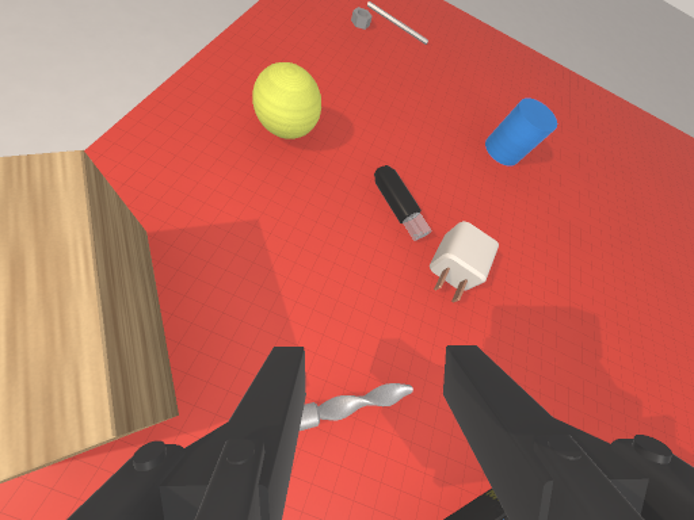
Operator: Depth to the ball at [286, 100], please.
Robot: Around 16.7 centimeters
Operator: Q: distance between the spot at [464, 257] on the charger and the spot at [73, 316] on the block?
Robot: Around 16.8 centimeters
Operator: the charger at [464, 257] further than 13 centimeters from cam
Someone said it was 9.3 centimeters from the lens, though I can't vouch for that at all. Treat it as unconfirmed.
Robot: Yep
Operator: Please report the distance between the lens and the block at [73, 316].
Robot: Around 8 centimeters
